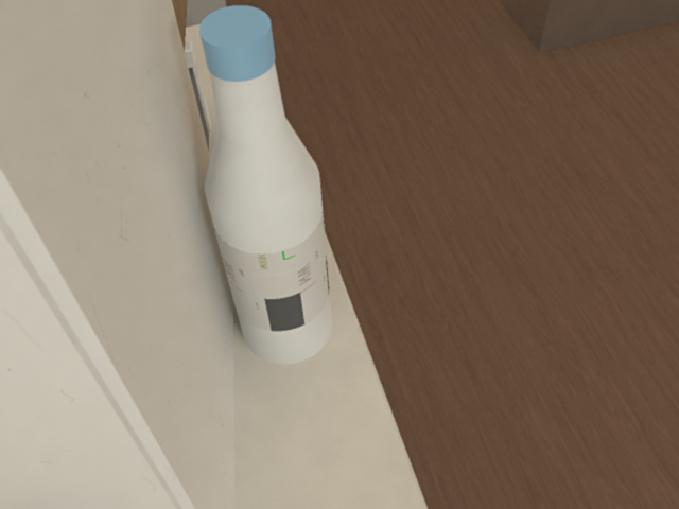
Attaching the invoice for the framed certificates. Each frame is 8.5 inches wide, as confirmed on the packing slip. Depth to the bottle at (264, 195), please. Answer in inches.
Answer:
approximately 13.7 inches
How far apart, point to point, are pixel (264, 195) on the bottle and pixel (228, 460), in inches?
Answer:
approximately 6.1 inches
